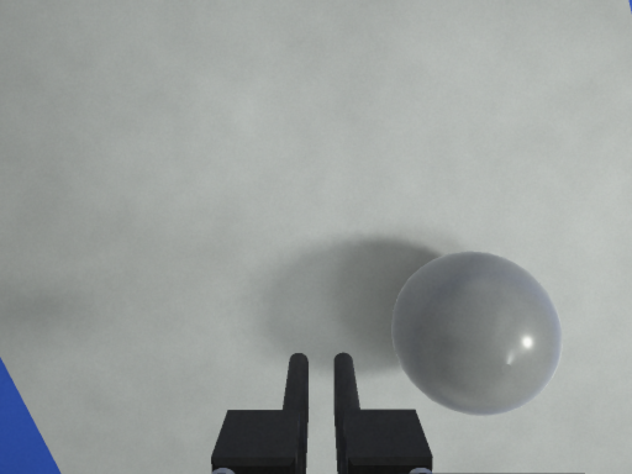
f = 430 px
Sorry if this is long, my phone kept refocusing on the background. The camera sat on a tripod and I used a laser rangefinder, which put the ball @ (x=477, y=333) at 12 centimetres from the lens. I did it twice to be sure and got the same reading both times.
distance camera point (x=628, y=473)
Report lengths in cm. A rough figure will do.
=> 19
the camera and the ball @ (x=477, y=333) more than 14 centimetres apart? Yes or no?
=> no
